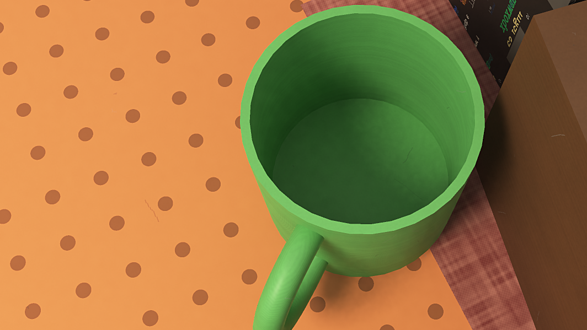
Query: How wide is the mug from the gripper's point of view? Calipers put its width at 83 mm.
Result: 83 mm.
